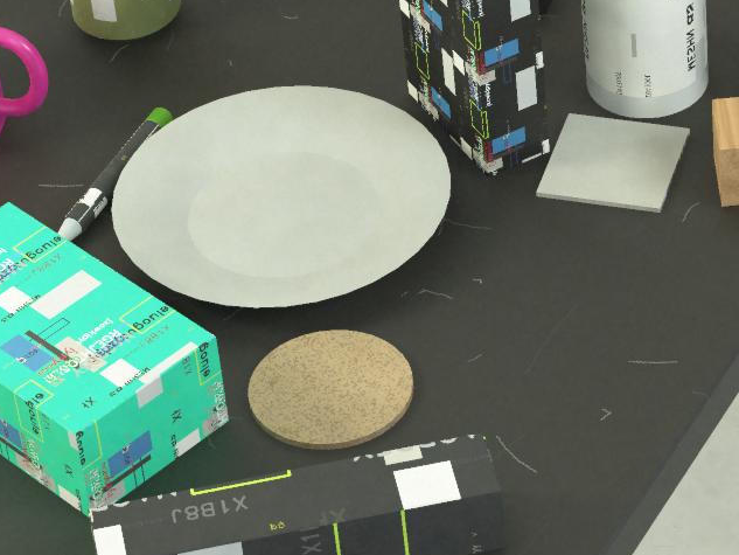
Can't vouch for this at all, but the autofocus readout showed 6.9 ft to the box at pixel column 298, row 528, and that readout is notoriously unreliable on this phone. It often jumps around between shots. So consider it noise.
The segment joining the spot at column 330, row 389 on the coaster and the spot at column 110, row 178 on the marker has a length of 0.7 ft.
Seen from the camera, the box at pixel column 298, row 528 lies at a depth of 5.9 ft.
